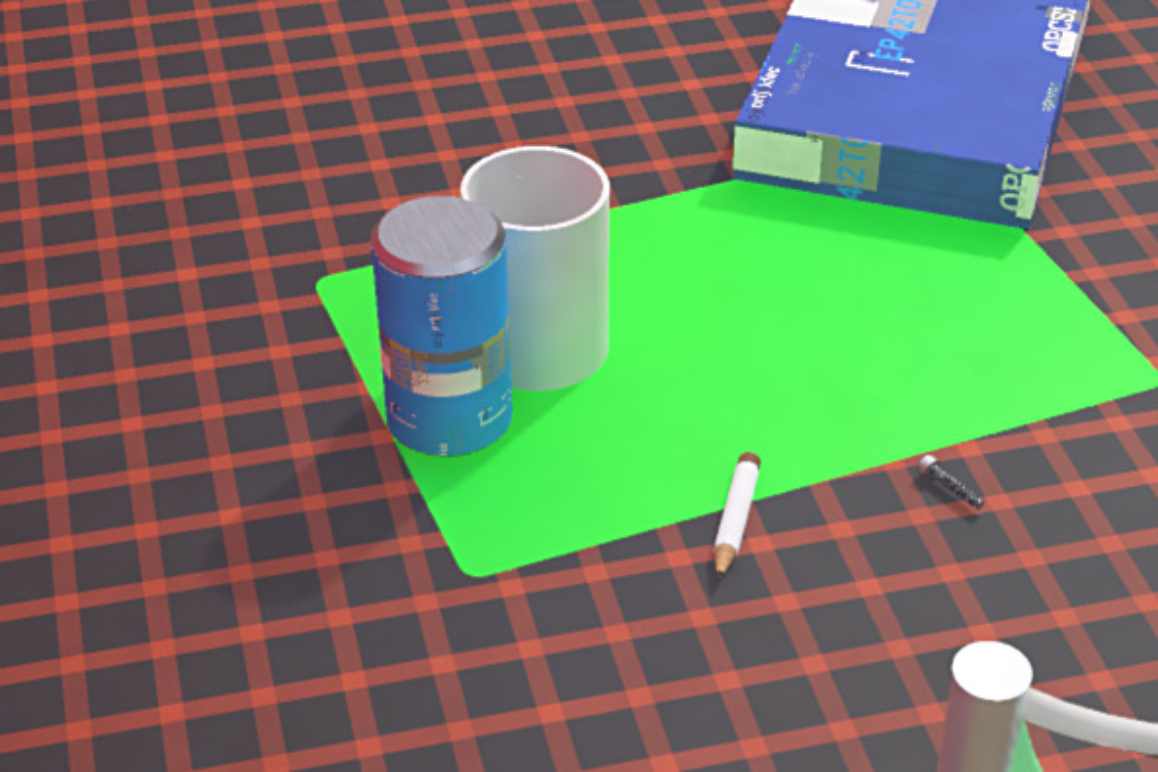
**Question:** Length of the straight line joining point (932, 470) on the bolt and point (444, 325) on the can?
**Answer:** 25.8 cm

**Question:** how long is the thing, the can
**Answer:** 13.2 cm

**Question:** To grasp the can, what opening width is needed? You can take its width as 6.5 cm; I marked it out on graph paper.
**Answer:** 6.5 cm

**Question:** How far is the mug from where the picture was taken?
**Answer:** 109.4 cm

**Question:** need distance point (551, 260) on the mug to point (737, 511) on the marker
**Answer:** 16.1 cm

